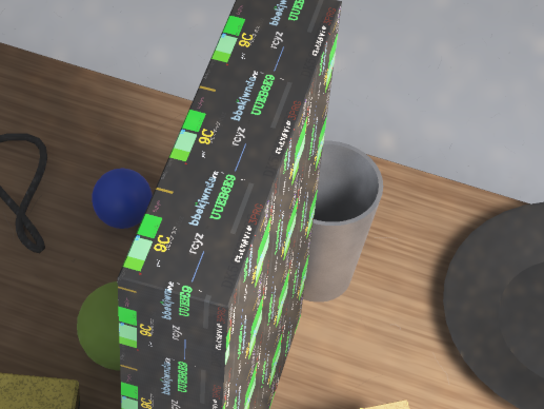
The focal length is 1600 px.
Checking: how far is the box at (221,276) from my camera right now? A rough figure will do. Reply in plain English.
The box at (221,276) sits 75 centimetres from the camera.
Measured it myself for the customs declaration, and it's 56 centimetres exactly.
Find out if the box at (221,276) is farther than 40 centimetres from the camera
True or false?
True
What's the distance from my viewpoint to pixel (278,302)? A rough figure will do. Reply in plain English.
Along the camera's viewing axis, pixel (278,302) is 70 centimetres out.
